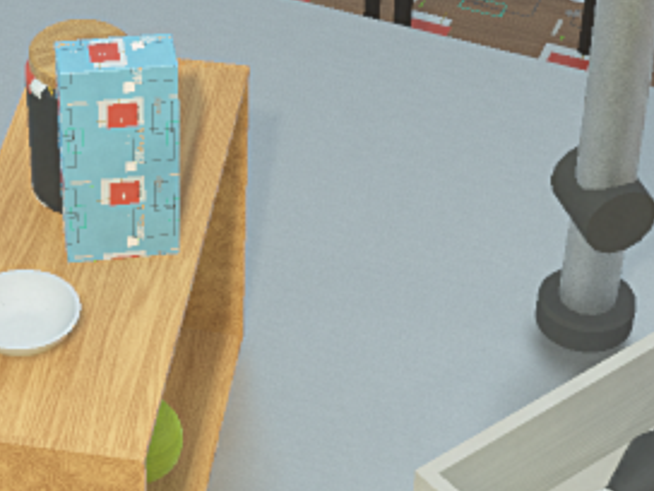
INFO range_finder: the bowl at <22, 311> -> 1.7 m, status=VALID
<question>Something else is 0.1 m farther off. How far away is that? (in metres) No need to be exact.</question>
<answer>1.8</answer>
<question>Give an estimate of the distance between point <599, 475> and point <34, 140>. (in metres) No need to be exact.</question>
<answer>0.6</answer>
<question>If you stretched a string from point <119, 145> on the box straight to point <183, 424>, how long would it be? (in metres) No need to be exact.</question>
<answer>0.5</answer>
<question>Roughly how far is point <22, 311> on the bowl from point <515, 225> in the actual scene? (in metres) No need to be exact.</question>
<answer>0.7</answer>
